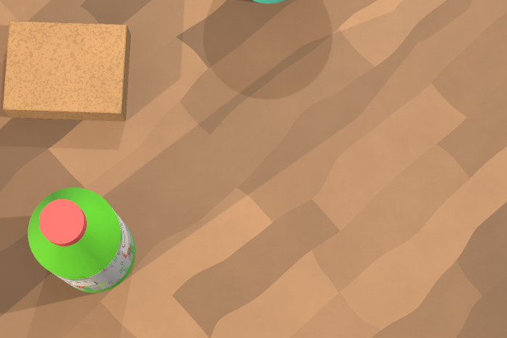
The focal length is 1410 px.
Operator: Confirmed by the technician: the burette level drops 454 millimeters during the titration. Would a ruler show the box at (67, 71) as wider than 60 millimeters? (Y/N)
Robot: Y.
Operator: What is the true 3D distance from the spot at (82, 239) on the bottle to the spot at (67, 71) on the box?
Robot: 187 millimeters.
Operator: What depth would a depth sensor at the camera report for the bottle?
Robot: 951 millimeters.
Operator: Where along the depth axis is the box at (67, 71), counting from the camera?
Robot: 1088 millimeters.
